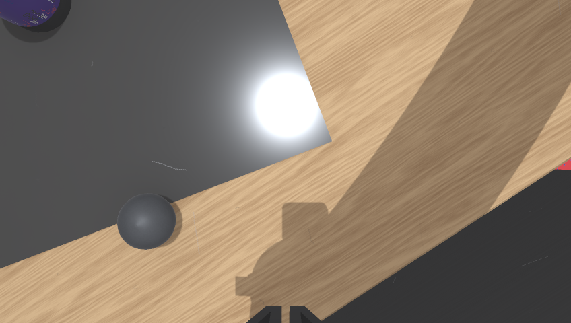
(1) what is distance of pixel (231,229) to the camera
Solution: 32.5 cm
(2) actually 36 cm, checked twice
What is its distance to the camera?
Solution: 36 cm
